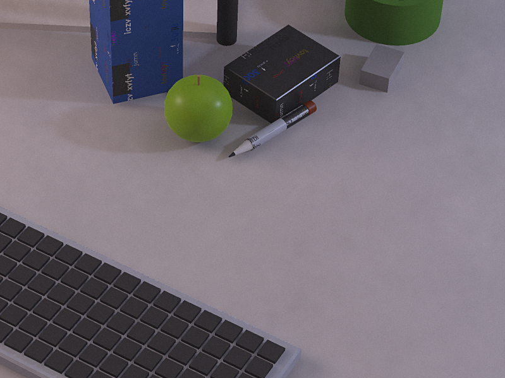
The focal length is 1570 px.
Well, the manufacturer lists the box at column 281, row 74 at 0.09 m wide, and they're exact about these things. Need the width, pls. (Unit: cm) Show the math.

True span = 9.0 cm (your figure)
So the width is 9.0 cm.
